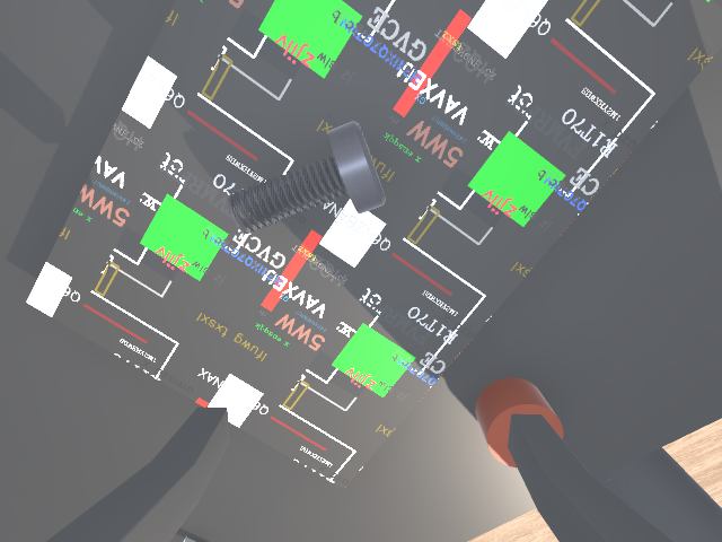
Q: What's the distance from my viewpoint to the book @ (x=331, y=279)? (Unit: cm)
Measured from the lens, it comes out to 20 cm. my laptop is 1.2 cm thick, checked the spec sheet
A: 20
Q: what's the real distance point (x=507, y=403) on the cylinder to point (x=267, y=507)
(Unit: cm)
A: 16.2
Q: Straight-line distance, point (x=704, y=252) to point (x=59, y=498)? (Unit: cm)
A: 39.6
